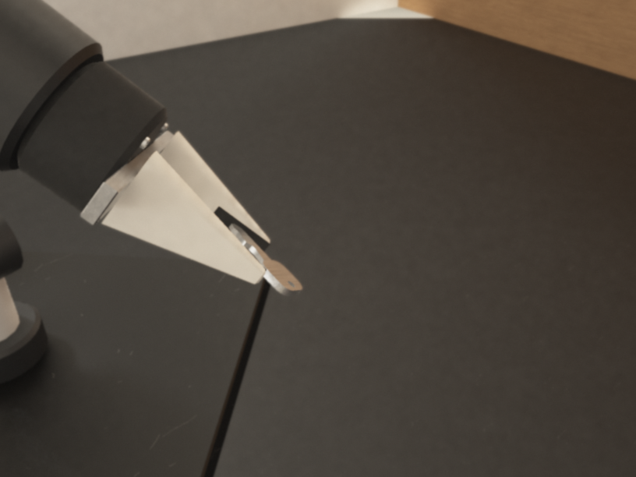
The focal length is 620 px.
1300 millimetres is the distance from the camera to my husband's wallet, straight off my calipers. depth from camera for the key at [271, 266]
Depth: 269 millimetres.

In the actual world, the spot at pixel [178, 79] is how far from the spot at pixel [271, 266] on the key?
Estimated: 3298 millimetres.

